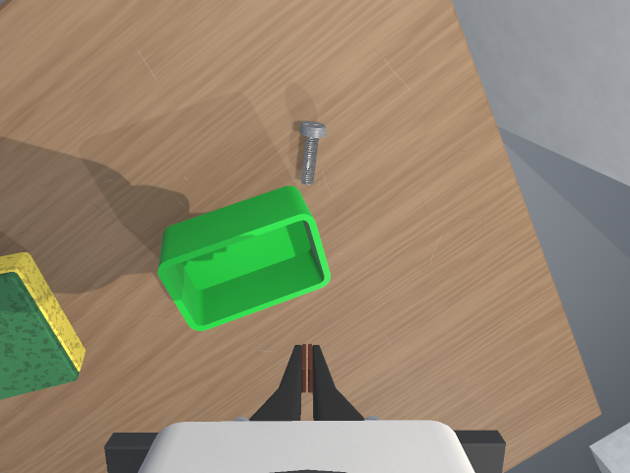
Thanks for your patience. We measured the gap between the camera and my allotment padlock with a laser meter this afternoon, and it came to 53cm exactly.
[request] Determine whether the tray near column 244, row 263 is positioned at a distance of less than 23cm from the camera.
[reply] no
